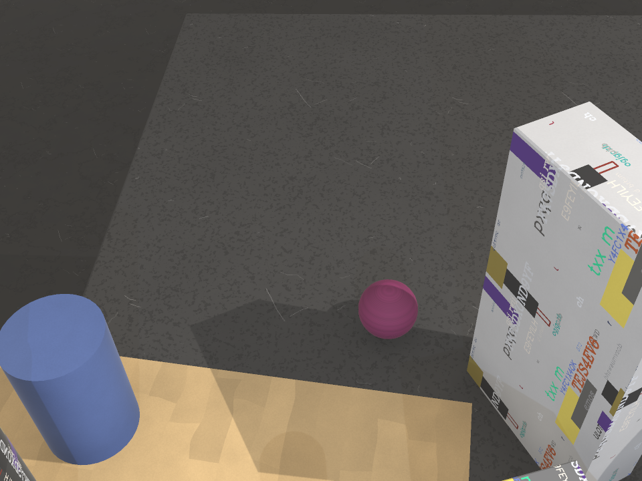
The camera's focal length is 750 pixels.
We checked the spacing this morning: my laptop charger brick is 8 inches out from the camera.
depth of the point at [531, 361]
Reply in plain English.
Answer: Its depth is about 14.6 inches.
